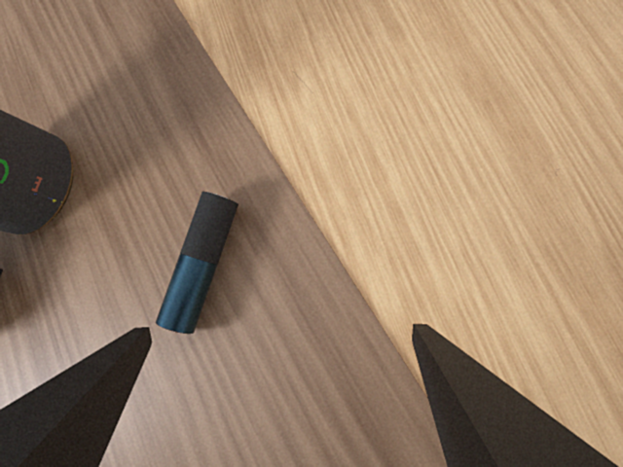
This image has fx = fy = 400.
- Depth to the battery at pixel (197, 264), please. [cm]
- About 18.2 cm.
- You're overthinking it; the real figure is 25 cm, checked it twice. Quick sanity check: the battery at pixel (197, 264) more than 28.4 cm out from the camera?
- No.
